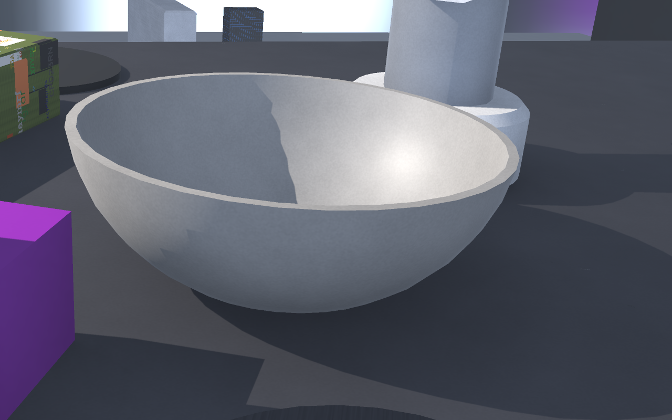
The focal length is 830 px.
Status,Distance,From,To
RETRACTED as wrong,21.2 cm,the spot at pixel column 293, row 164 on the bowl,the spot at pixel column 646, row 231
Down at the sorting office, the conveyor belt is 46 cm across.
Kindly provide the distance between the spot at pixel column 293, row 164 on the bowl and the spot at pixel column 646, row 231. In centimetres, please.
14
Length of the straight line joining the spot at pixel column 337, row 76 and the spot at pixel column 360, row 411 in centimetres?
39.9
